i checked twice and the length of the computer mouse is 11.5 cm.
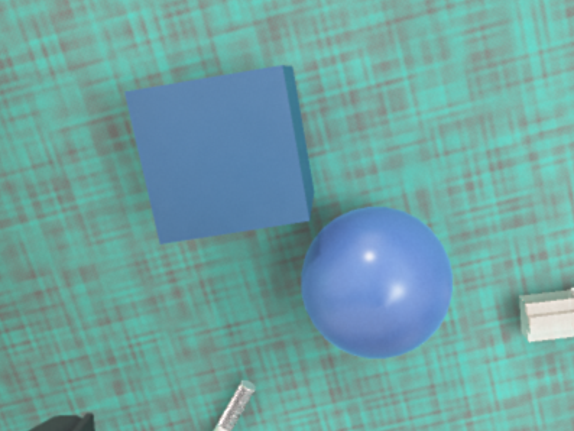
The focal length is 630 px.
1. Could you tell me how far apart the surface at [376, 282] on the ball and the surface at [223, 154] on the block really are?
4.6 cm
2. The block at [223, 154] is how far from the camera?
14.5 cm
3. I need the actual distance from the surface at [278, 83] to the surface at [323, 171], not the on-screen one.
4.5 cm
